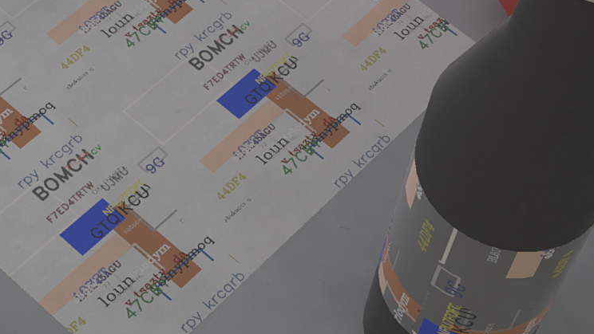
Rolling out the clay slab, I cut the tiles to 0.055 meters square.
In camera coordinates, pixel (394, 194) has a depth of 0.575 meters.
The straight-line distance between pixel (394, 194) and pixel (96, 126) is 0.12 meters.
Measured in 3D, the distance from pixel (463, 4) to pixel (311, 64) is 0.075 meters.
